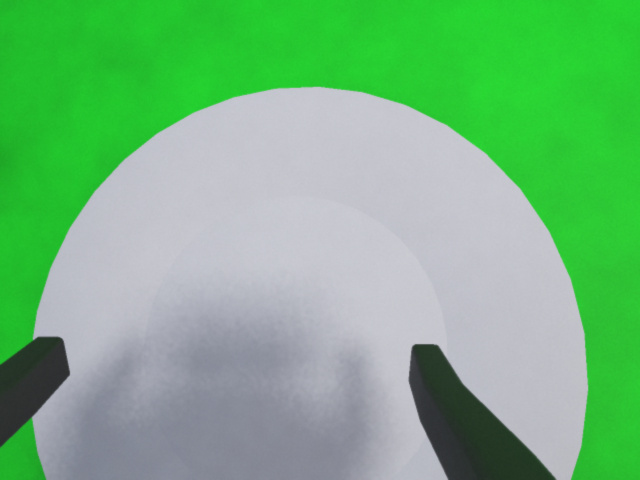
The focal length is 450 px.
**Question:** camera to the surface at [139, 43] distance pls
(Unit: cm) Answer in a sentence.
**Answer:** The camera is separated from the surface at [139, 43] by 26 cm.

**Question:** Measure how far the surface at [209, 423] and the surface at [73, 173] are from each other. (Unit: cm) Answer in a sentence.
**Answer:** A string stretched from the surface at [209, 423] to the surface at [73, 173] would measure 15.4 cm.

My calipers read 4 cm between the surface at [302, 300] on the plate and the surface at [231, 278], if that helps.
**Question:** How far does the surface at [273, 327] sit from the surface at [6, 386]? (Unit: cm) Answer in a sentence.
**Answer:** Going straight from the surface at [6, 386] to the surface at [273, 327] covers 13.4 cm.

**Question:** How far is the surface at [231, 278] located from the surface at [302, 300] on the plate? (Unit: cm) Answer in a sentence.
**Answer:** The direct distance between the surface at [302, 300] on the plate and the surface at [231, 278] works out to 4 cm.

